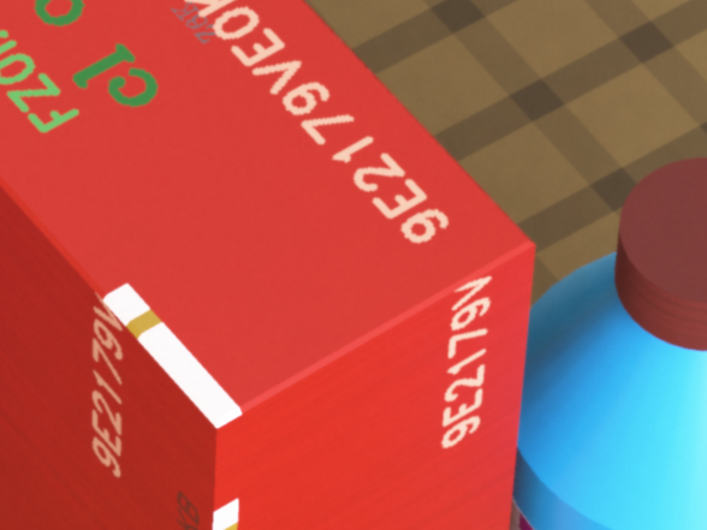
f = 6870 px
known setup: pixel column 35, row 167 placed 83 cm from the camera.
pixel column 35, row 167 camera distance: 83 cm
